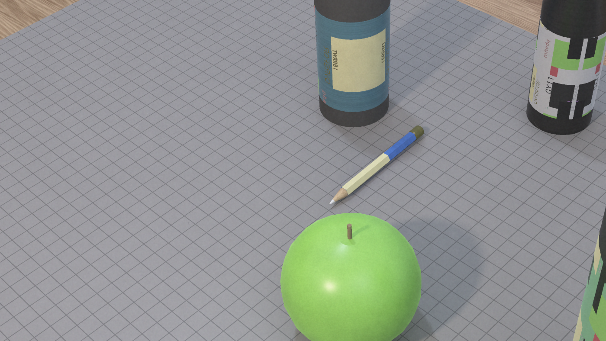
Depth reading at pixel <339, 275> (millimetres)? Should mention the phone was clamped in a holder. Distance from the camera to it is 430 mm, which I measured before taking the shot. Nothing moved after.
430 mm

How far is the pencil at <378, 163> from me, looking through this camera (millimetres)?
566 mm

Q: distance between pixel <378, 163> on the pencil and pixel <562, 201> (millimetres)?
112 mm

